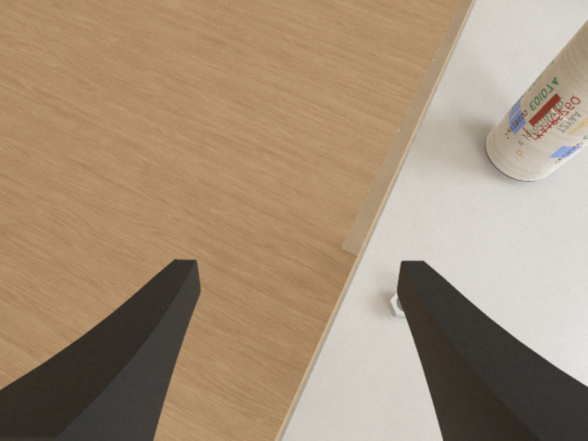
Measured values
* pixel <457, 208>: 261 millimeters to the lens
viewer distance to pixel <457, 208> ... 261 millimeters
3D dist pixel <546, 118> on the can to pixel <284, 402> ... 1014 millimeters
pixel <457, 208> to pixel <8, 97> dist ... 1759 millimeters
